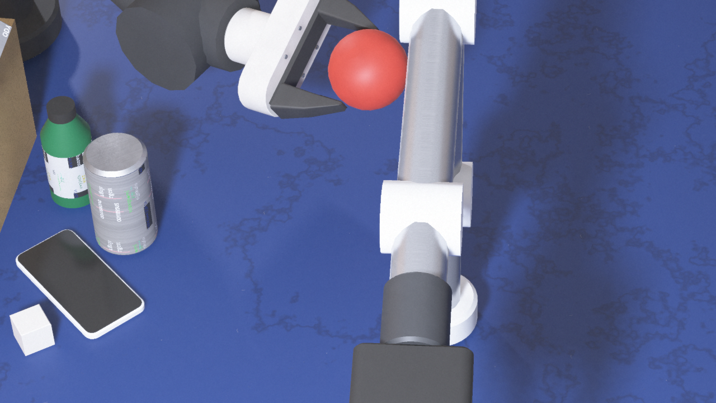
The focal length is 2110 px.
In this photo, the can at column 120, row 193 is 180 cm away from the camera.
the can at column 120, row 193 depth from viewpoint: 180 cm
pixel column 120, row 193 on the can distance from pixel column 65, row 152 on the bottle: 8 cm
